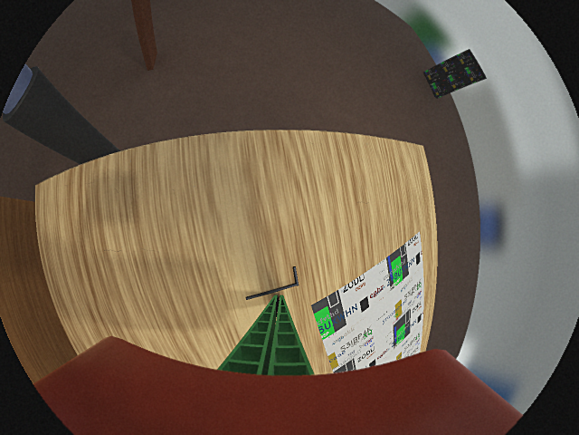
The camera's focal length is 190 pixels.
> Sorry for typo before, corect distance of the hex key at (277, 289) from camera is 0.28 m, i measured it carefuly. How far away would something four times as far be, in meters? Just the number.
1.12
